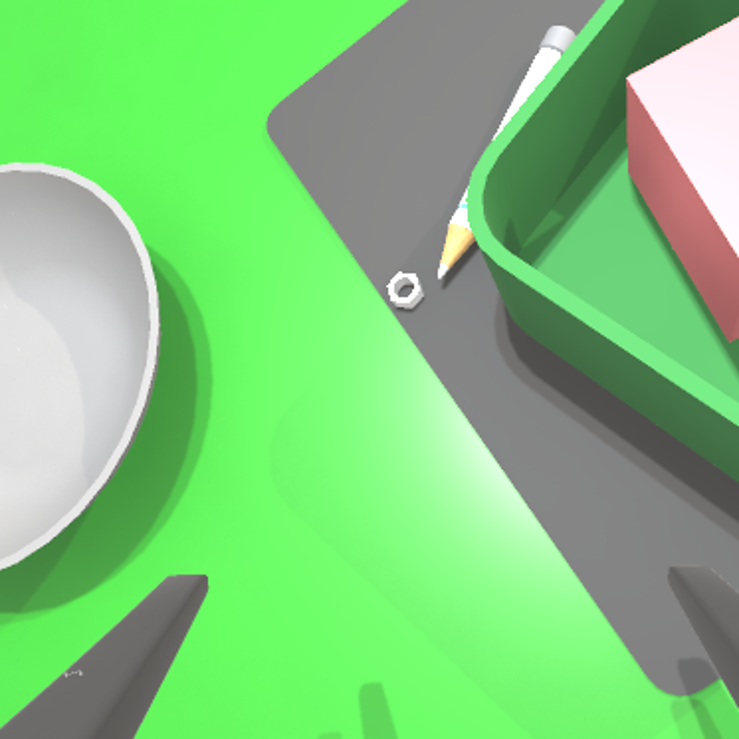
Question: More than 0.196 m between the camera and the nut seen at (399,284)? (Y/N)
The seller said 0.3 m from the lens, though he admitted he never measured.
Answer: Y

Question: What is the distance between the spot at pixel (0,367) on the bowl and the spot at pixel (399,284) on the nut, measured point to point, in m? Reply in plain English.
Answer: About 0.156 m.

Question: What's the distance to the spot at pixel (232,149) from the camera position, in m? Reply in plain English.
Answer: Around 0.282 m.

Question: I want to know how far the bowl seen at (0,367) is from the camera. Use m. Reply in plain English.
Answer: It's roughly 0.285 m from the lens.

